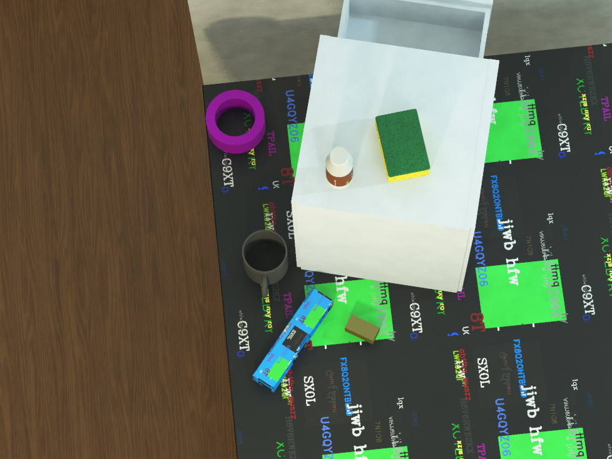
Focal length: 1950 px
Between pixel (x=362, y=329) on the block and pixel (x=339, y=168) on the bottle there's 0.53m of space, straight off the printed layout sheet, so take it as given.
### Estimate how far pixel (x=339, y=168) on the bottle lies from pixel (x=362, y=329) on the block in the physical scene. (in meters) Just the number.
0.53

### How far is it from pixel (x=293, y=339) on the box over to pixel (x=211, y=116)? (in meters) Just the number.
0.5

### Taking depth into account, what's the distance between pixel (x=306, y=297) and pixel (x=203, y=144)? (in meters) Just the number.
1.18

